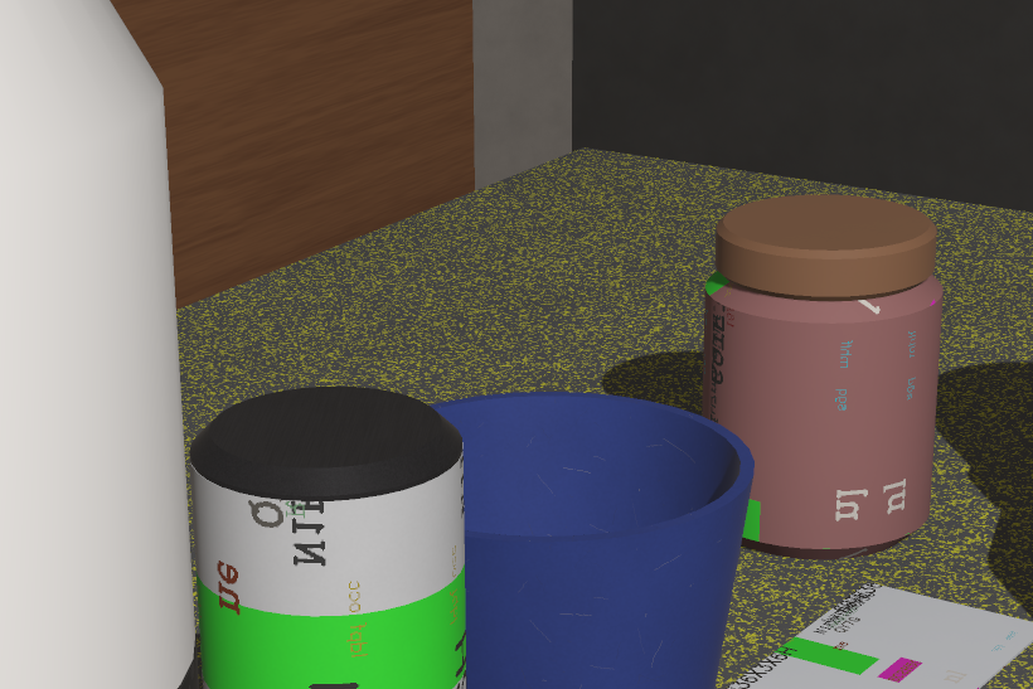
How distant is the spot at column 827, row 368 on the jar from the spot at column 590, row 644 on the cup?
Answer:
~22.2 cm.
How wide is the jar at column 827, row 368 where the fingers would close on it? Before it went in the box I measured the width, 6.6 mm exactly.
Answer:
About 6.6 cm, going by the photo. Is 6.6 mm a typo?
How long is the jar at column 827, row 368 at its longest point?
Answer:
~10.9 cm.
